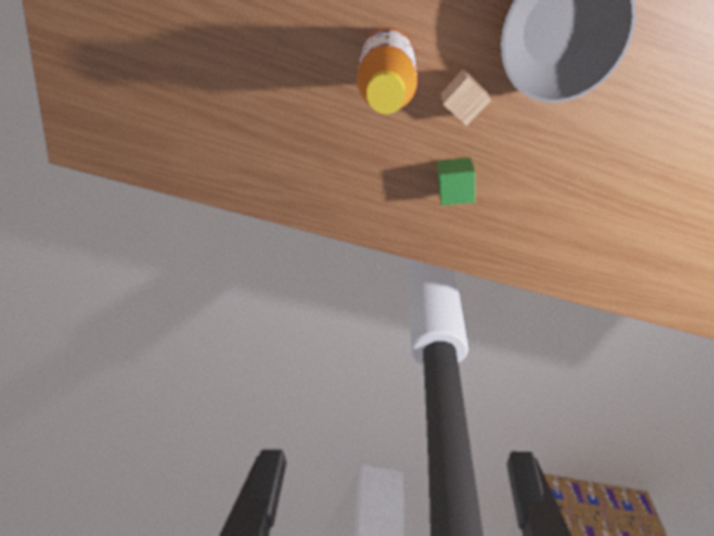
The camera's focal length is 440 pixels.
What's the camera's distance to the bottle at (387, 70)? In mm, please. Around 350 mm.
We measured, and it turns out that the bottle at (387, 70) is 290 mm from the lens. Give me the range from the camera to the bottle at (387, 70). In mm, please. Using the given value, 290 mm.
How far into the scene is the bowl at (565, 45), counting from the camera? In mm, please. 350 mm from the camera.
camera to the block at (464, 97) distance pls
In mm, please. That's 360 mm.
